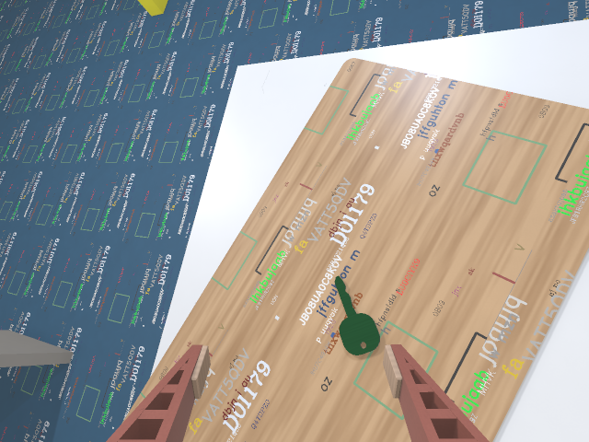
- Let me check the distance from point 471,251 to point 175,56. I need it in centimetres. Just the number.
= 191.8
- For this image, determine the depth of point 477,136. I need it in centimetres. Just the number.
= 23.8
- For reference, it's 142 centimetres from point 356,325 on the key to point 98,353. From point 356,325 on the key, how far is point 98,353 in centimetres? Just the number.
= 142
